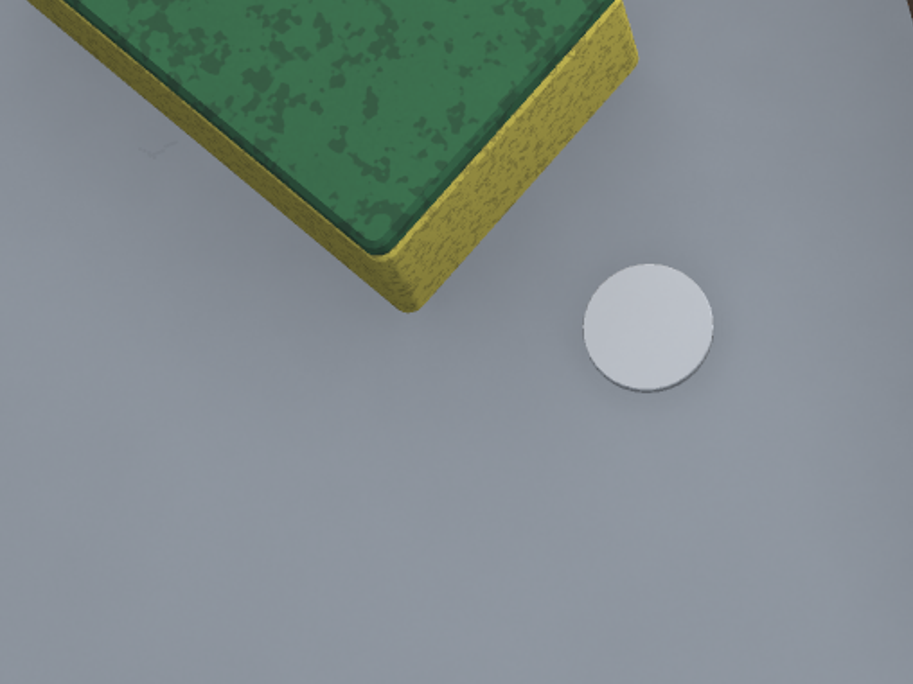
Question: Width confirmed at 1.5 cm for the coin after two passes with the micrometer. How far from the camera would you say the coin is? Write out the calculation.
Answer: Actual size = 1.5 cm (as stated)
Edge pixels: (583, 328), (712, 328)
Size in pixels = 712 - 583 = 129 px
Focal length ≈ 4370 px
Depth = focal length · actual size / size in pixels = 4370 · 1.5 / 129 = 50.8 cm
